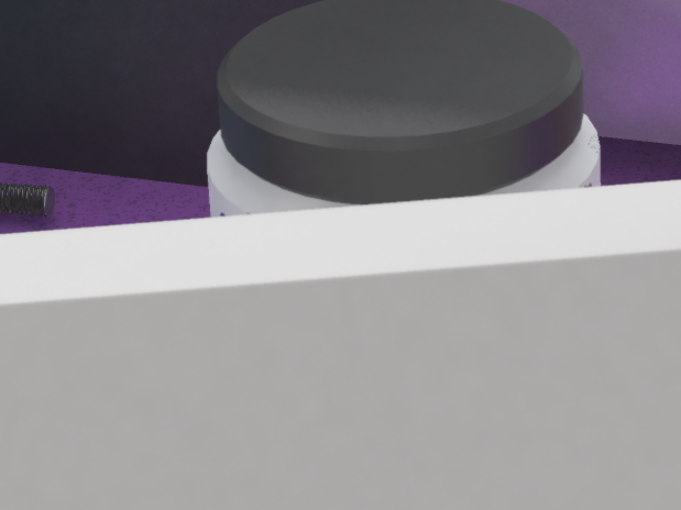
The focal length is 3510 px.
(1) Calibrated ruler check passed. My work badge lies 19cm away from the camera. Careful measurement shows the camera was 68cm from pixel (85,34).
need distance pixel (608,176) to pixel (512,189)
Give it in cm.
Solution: 16.3cm
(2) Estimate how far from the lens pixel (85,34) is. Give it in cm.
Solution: 68cm
